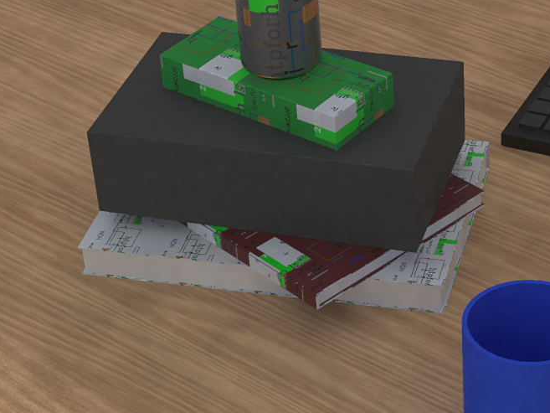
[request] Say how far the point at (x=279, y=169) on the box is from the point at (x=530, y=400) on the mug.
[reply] 0.248 m
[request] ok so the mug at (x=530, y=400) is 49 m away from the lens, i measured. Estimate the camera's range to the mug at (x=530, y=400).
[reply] That 49 m doesn't fit this picture. I'd estimate 0.943 m.
